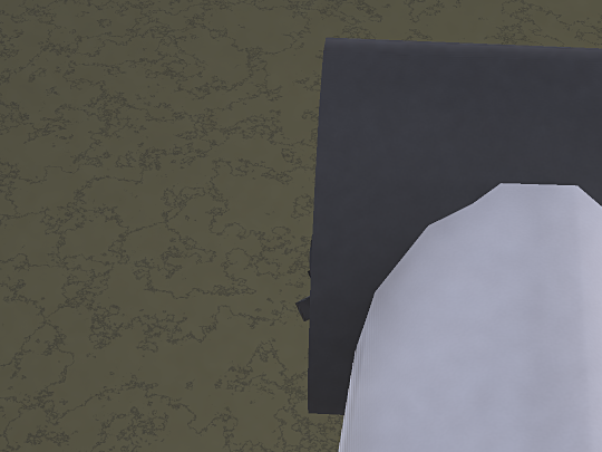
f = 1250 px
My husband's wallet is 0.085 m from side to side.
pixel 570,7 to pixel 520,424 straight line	2.19 m.
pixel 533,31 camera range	2.271 m.
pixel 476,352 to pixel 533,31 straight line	2.085 m.
